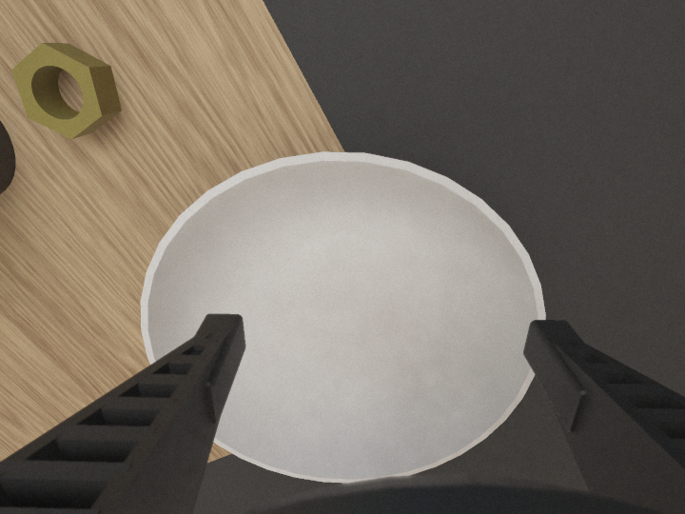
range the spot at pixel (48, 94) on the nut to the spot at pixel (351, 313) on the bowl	6.8 inches
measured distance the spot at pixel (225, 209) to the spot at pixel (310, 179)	1.5 inches
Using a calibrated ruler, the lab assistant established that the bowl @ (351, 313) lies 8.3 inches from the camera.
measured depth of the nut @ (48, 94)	6.5 inches
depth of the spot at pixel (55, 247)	8 inches
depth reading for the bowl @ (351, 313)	8.3 inches
